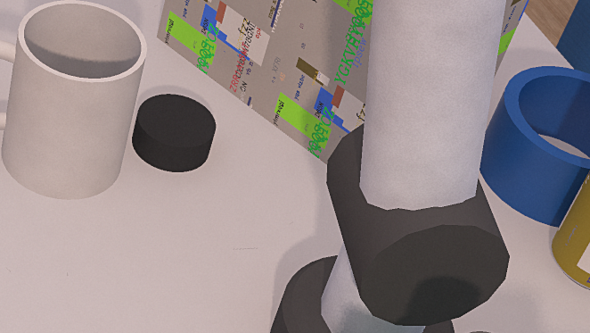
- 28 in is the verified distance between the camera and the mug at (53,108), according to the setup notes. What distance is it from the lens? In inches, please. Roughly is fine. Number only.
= 28
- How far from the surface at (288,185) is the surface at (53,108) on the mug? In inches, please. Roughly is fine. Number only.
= 6
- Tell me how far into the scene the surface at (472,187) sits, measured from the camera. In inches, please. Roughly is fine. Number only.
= 24
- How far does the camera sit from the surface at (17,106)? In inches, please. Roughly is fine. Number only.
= 29
